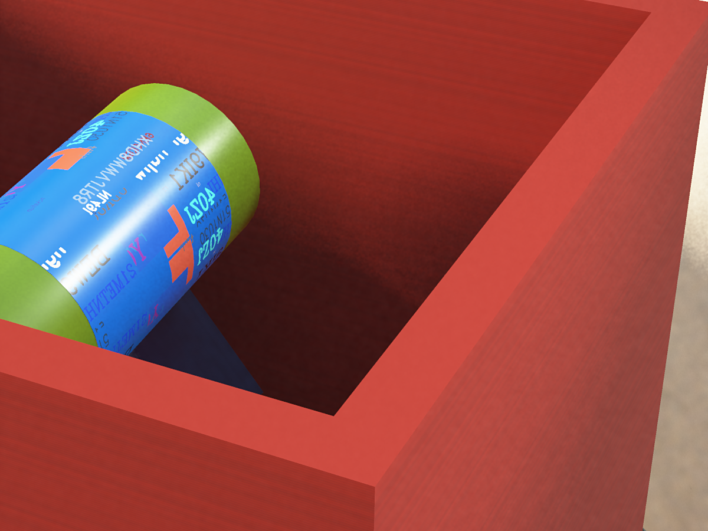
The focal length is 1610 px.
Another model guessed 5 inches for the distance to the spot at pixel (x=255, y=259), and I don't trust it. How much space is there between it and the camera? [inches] 18.5 inches
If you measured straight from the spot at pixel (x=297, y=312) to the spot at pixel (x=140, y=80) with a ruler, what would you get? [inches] 3.2 inches
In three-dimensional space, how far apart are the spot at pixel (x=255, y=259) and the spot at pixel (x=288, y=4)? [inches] 3.3 inches
